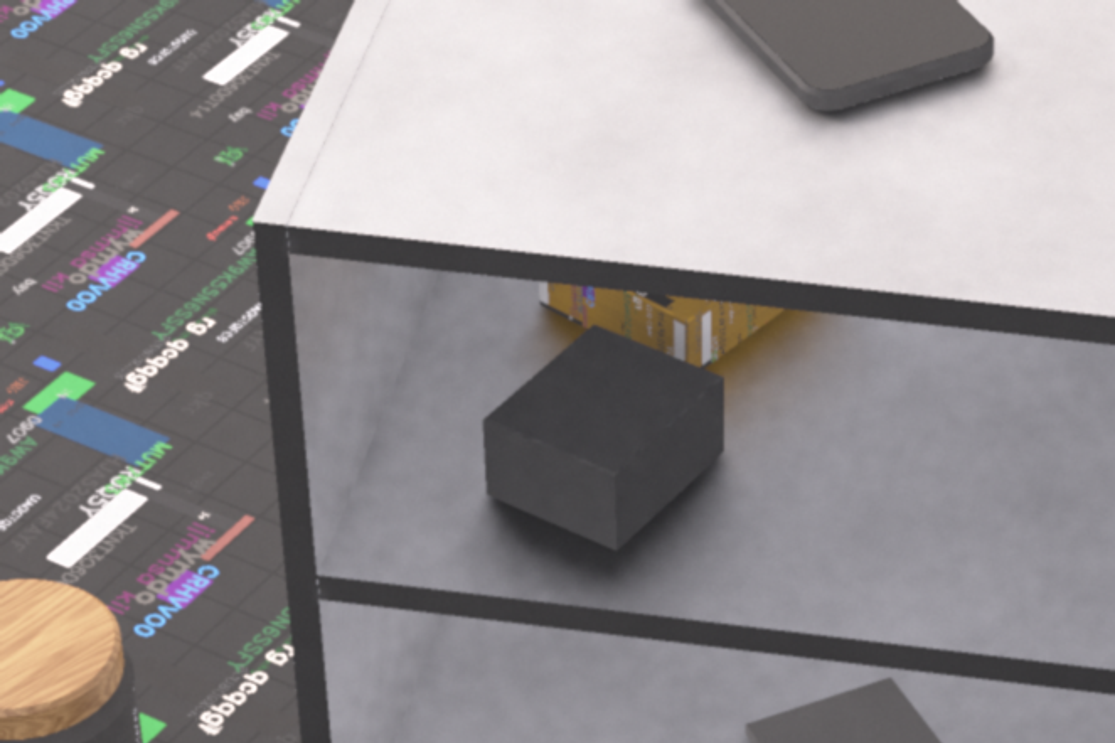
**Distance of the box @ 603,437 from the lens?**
Roughly 146 centimetres.

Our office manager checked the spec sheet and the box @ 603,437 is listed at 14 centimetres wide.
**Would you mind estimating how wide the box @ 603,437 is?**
14 centimetres

